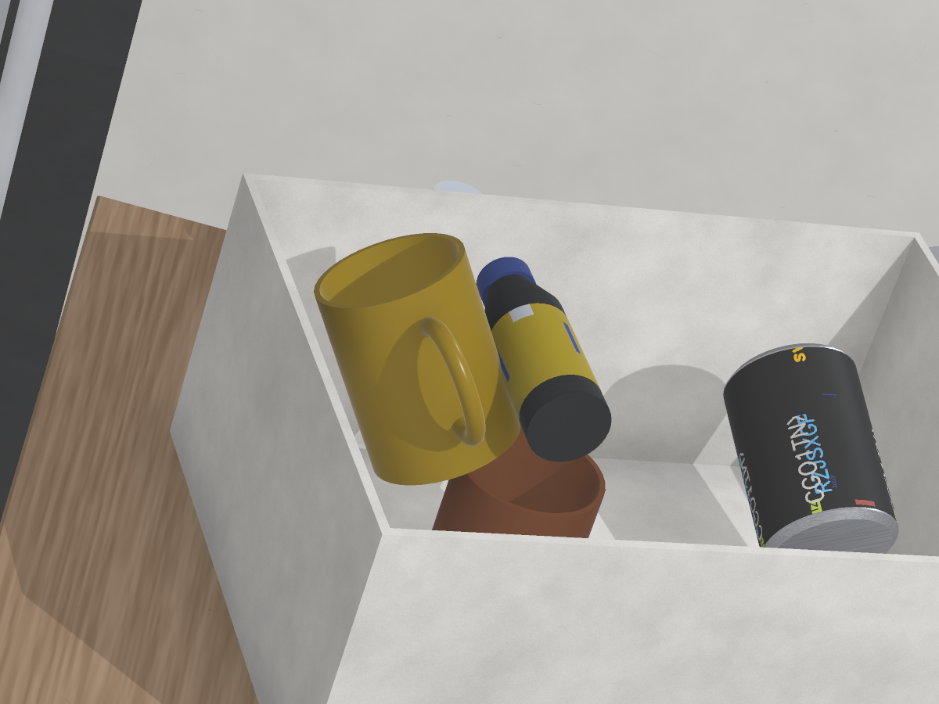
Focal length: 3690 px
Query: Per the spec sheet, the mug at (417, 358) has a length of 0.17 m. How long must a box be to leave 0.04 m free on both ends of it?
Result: 0.25 m.
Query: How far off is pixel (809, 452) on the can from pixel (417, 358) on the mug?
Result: 0.3 m.
